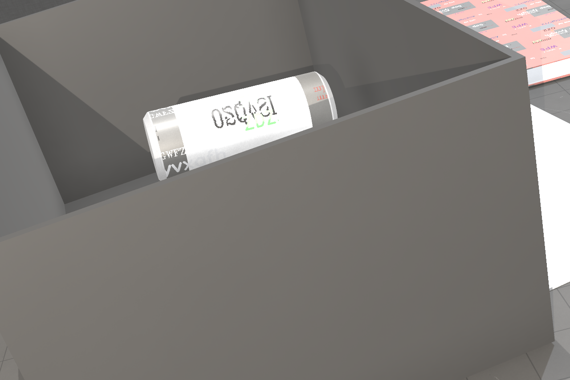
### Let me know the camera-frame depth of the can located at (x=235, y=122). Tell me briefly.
Approximately 58.5 cm.

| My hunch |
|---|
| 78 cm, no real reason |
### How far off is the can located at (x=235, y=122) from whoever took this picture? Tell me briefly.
Roughly 58.5 cm from the viewpoint.

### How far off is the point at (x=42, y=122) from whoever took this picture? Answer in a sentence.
It's about 71.2 cm away.

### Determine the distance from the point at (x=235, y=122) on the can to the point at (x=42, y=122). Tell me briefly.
21.4 cm

